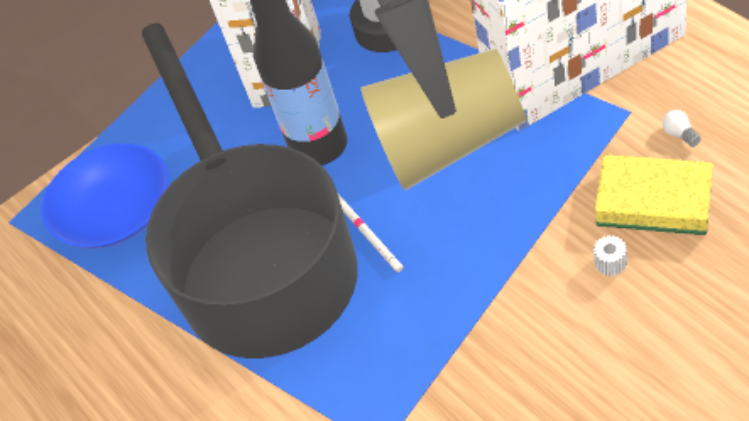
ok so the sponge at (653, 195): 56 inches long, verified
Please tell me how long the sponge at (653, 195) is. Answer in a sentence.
It looks closer to 4 inches, so I'd double-check that 56 inches.
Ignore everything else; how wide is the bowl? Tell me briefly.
About 4.9 inches.
